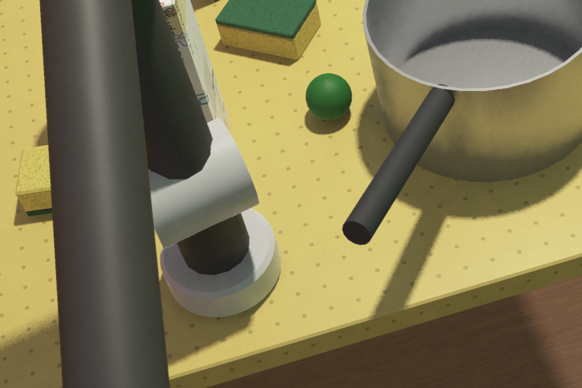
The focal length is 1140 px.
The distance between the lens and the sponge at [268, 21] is 43.5 in.
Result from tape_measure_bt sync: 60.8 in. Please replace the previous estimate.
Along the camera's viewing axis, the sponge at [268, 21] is 60.8 in out.
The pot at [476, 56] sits 58.7 in from the camera.
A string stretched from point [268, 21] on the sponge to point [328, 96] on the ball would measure 7 in.
